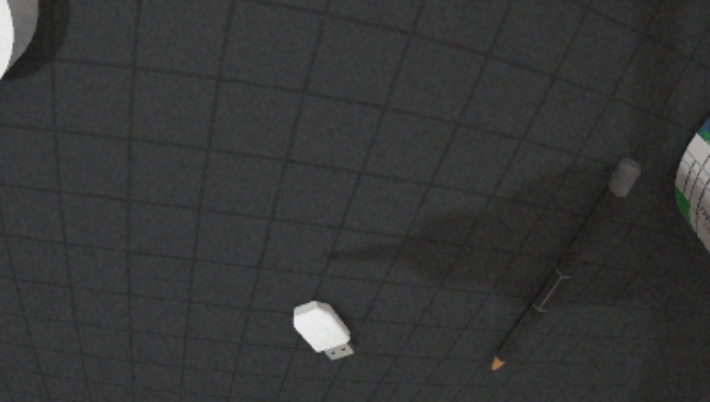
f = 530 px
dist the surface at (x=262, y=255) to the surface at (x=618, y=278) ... 176 mm
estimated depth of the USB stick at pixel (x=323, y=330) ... 227 mm
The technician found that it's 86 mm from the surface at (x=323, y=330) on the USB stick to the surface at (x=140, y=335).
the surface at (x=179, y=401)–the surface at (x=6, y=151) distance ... 173 mm
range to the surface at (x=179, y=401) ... 268 mm
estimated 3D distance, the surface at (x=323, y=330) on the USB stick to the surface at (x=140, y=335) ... 86 mm
